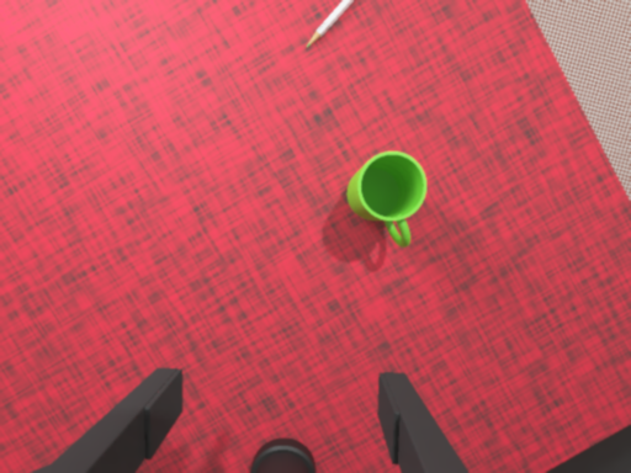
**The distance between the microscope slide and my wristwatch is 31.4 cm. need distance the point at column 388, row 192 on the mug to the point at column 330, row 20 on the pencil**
23.4 cm.

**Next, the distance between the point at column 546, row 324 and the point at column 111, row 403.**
61.1 cm.

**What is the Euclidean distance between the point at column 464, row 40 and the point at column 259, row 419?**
58.4 cm.

